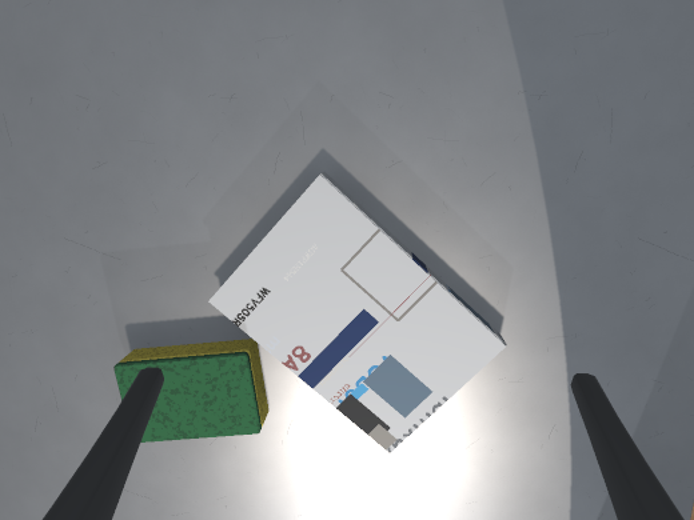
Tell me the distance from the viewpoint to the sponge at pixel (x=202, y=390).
About 364mm
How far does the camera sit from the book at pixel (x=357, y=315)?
About 354mm
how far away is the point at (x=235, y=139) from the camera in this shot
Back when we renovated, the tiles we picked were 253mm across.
About 356mm
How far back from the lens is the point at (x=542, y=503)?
About 401mm
